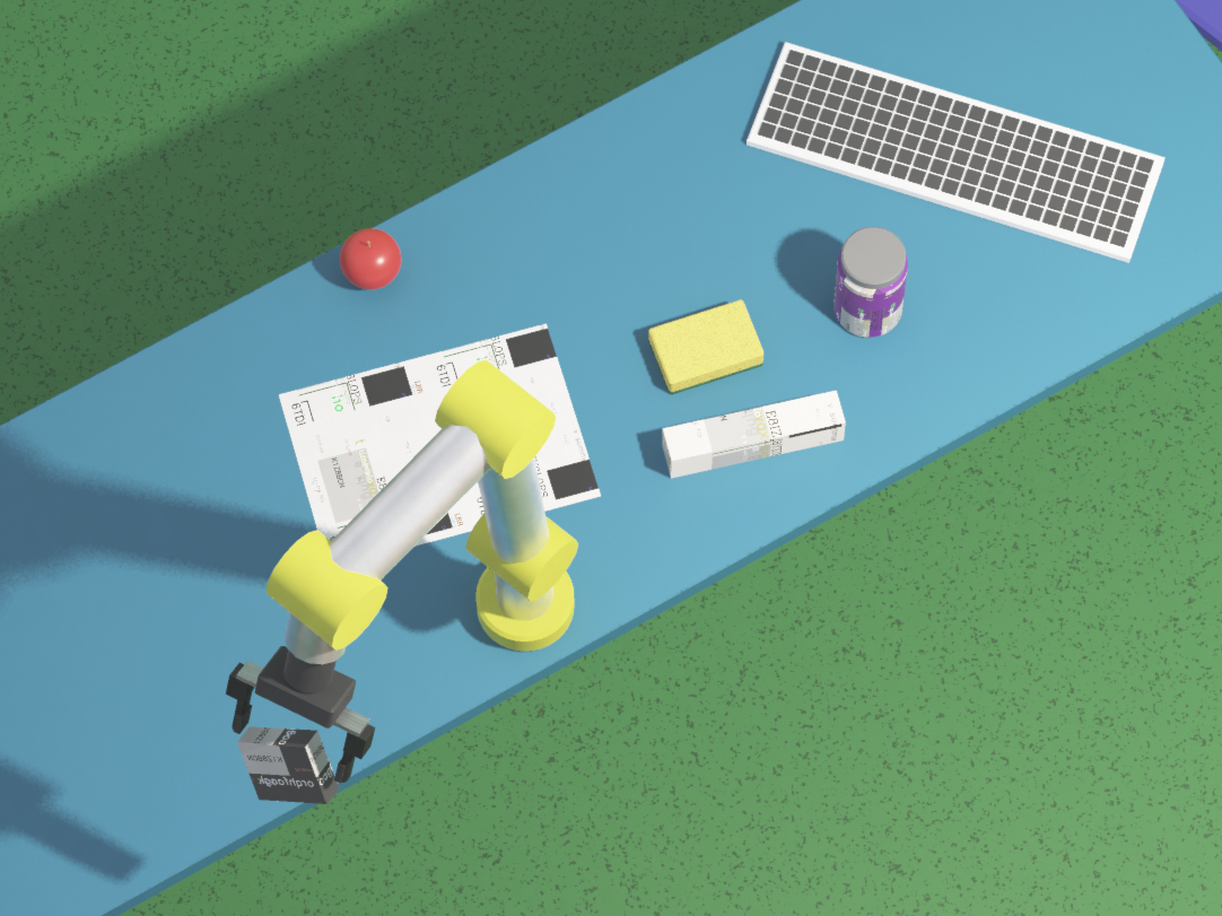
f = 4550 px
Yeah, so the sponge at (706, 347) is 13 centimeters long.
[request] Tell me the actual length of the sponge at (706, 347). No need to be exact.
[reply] 13 centimeters
